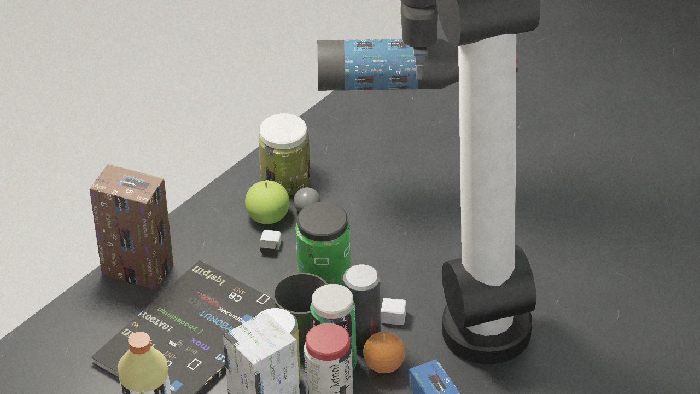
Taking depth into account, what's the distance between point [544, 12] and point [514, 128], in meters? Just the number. 0.87
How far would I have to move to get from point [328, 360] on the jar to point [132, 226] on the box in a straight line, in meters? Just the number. 0.4
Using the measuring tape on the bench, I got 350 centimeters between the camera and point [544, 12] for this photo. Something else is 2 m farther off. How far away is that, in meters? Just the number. 5.5
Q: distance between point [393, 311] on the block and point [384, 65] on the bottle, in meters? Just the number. 0.37
